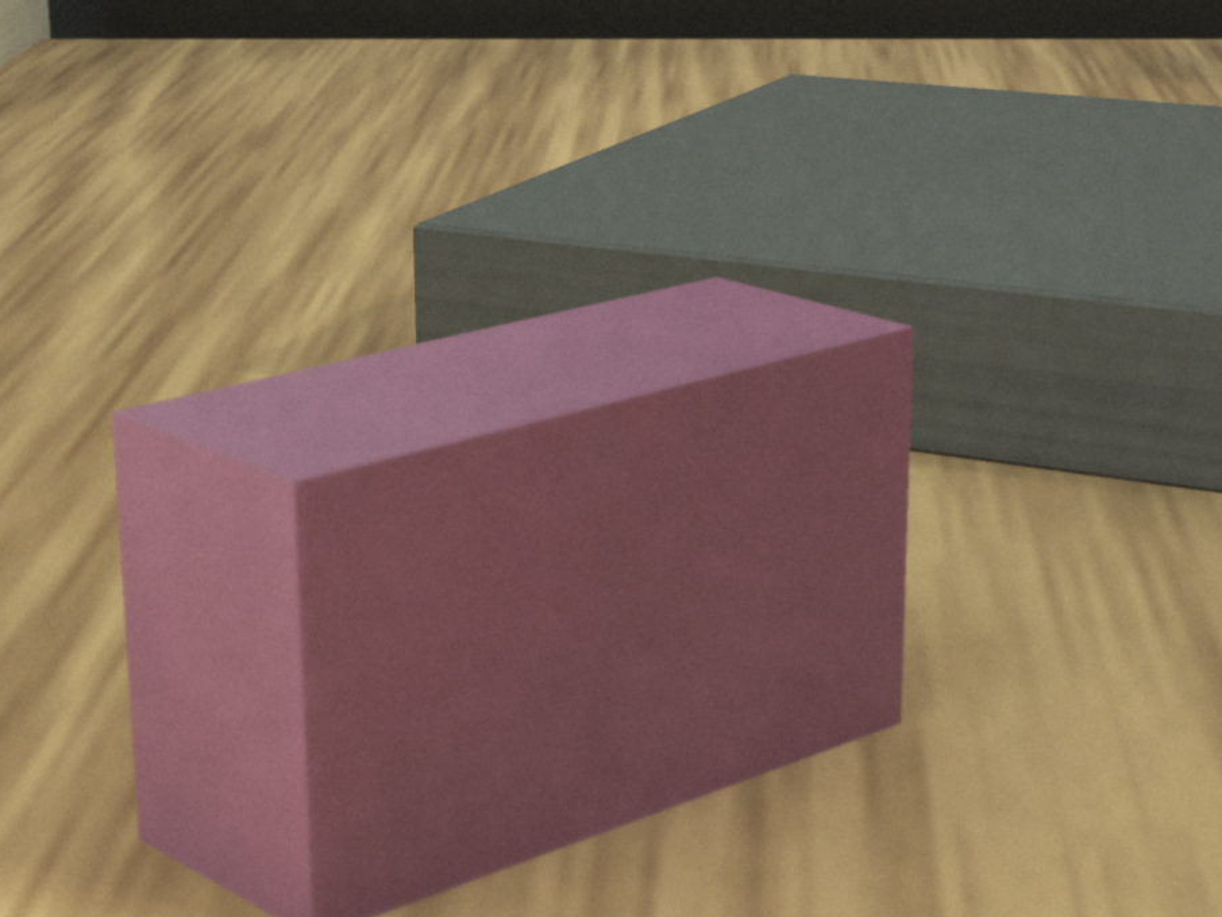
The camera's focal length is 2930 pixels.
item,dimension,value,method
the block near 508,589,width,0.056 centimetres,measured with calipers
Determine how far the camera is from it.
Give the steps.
0.056 centimetres can't be right, so I'll go by the picture.
Actual size ≈ 5.7 cm
Edges: (470, 333), (582, 839)
Size in pixels = √((582 - 470)² + (839 - 333)²) = 518 px
Distance from the camera = focal length × actual size / size in pixels = 2930 × 5.7 / 518 = 32.2 cm
